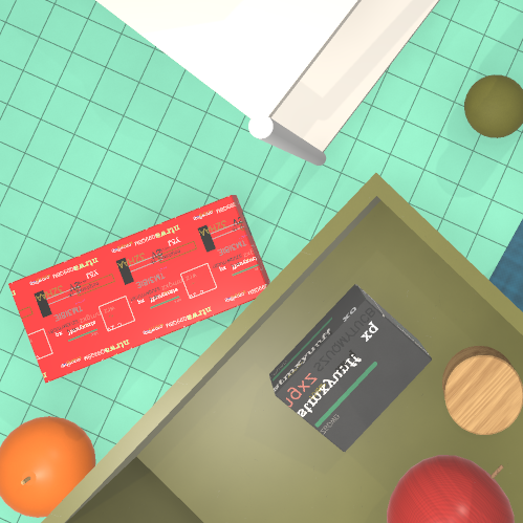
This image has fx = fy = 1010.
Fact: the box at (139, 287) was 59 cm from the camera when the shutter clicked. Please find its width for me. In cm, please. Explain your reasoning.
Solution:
Depth = 59.0 cm (given)
Edges: (121, 239), (160, 337)
Span in pixels = √((160 - 121)² + (337 - 239)²) = 105 px
Physical span = depth · span in pixels / focal length = 59.0 · 105 / 1010 = 6.1 cm
